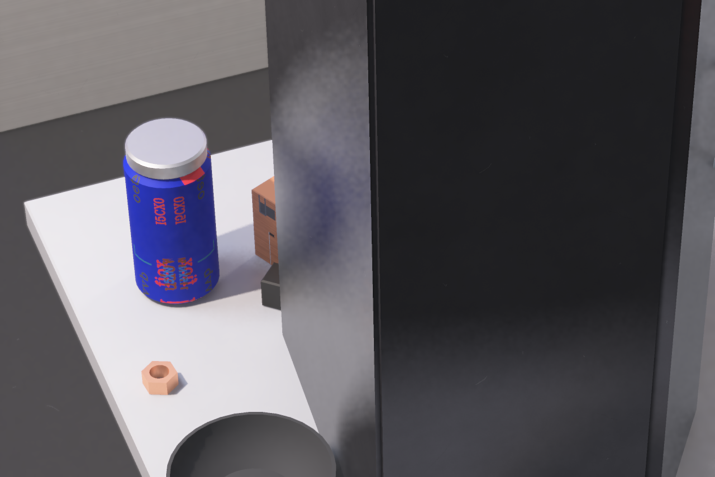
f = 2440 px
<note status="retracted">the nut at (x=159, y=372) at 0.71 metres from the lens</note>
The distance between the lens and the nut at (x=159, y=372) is 1.98 metres.
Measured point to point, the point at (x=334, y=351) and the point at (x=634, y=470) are 0.24 metres apart.
